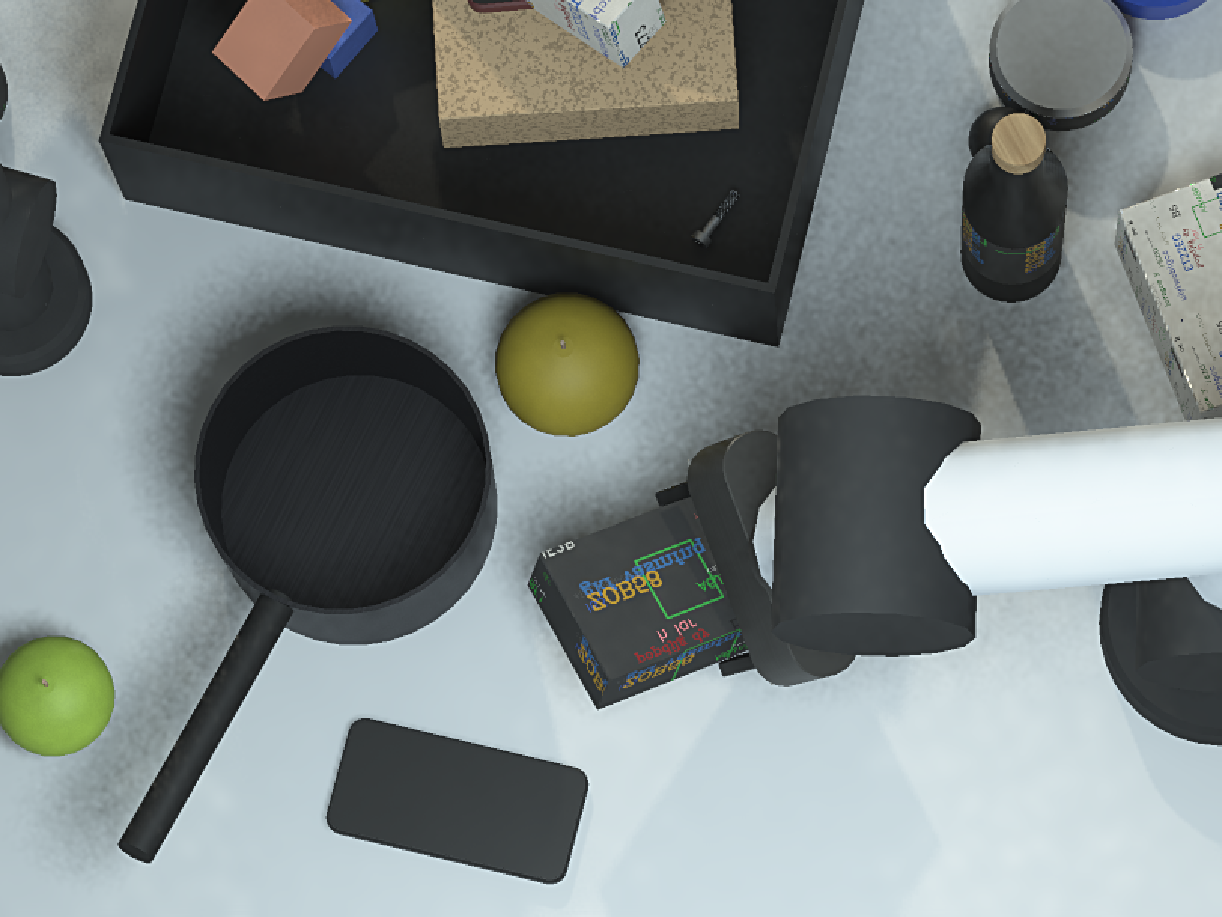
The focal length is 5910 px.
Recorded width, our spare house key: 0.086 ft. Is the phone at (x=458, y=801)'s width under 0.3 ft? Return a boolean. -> True
